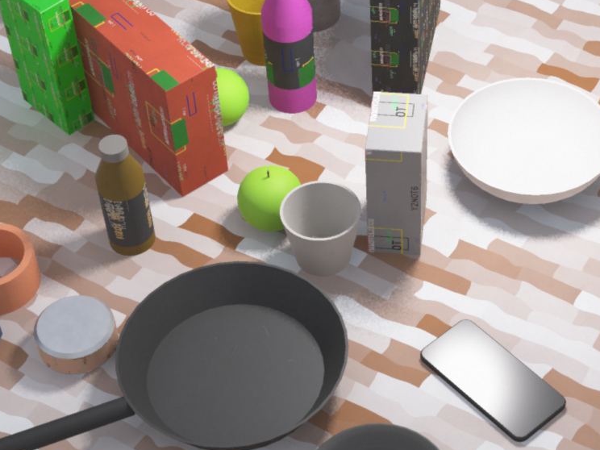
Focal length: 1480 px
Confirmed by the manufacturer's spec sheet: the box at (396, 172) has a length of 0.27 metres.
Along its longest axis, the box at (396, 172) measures 0.27 metres.
